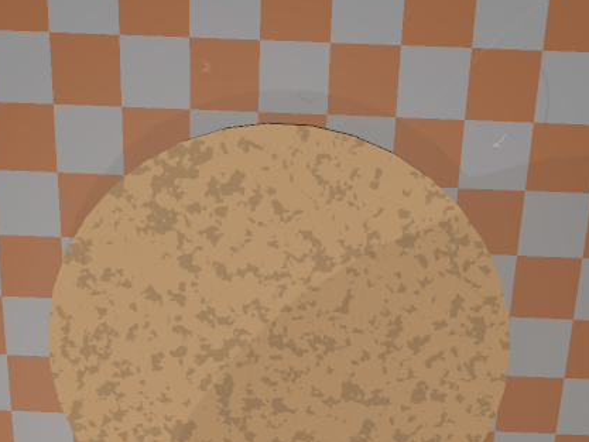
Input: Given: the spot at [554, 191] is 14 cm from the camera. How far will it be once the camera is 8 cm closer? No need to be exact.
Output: 6 cm
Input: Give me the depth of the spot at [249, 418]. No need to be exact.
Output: 15 cm
